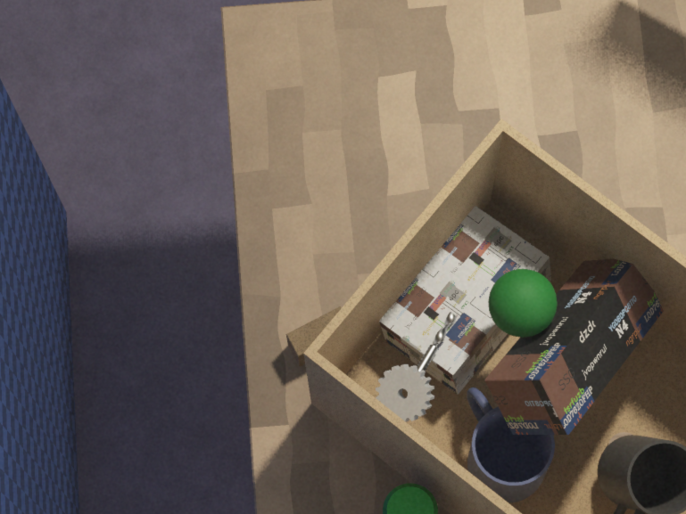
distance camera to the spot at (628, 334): 6.4 feet
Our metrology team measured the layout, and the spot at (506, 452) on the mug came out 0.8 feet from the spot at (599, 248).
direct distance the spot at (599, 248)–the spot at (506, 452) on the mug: 0.8 feet
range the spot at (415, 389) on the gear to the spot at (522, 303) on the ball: 0.5 feet
